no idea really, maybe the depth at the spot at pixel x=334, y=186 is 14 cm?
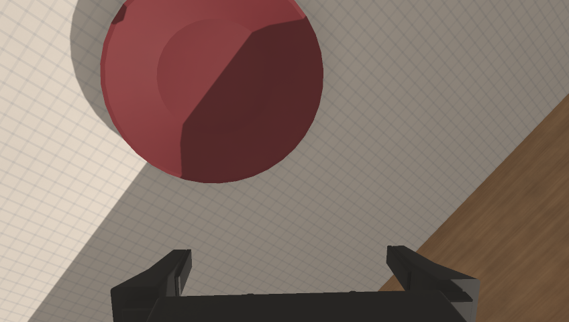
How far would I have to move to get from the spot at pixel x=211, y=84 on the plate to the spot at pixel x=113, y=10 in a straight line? 8.3 cm
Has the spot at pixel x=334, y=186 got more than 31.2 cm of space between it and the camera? yes
